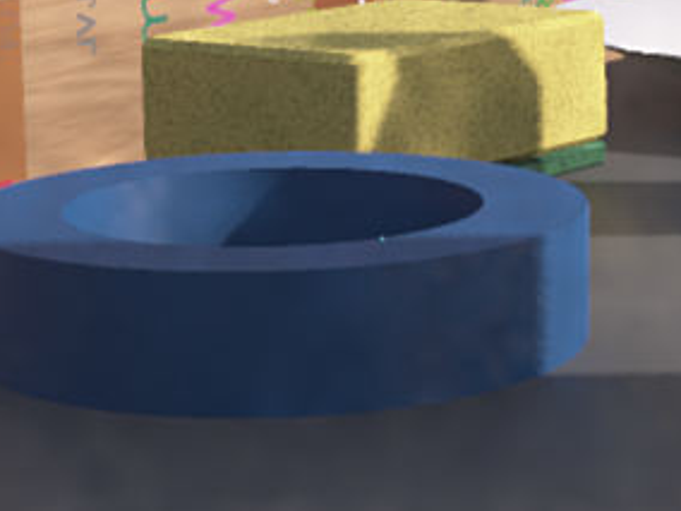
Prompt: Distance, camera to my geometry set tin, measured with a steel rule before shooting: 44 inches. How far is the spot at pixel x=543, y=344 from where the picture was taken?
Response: The spot at pixel x=543, y=344 has a depth from the camera of 16.4 inches.

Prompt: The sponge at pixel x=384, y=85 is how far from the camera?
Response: In camera coordinates, the sponge at pixel x=384, y=85 has a depth of 21.3 inches.

